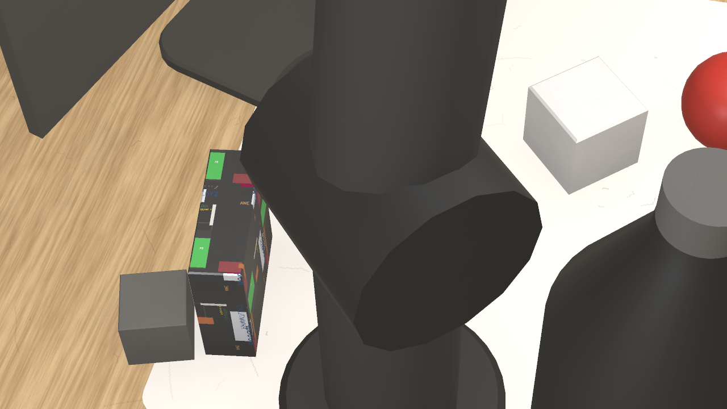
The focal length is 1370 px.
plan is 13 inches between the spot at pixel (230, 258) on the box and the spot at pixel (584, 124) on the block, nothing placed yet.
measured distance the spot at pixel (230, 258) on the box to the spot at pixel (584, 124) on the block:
8.6 inches
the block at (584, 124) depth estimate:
30.1 inches
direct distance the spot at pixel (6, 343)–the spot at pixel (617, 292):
16.5 inches
